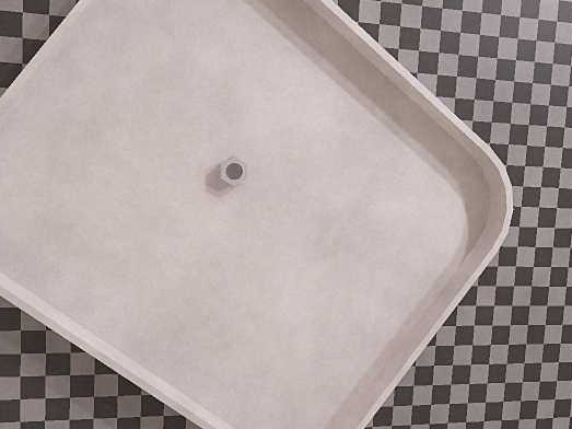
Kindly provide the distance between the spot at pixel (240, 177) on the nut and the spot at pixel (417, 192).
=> Measured point to point, the spot at pixel (240, 177) on the nut and the spot at pixel (417, 192) are 12.4 cm apart.
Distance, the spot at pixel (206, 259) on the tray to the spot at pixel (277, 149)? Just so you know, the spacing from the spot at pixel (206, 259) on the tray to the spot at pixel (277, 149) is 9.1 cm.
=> Taking depth into account, the spot at pixel (206, 259) on the tray and the spot at pixel (277, 149) are 9.1 cm apart.
